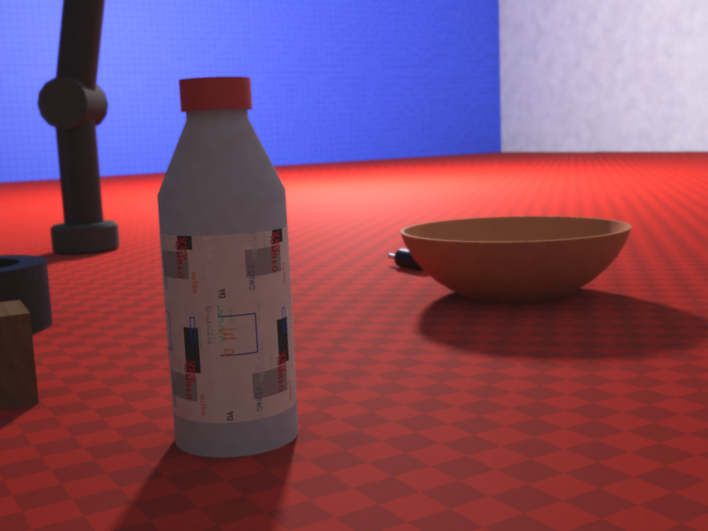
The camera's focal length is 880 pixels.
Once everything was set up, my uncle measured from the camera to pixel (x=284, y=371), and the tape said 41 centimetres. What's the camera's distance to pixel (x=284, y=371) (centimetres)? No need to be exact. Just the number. 41
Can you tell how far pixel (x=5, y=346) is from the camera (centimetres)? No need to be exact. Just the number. 49
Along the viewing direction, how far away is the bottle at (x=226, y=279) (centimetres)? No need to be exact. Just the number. 39
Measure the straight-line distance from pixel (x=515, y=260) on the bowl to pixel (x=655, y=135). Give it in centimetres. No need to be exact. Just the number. 362
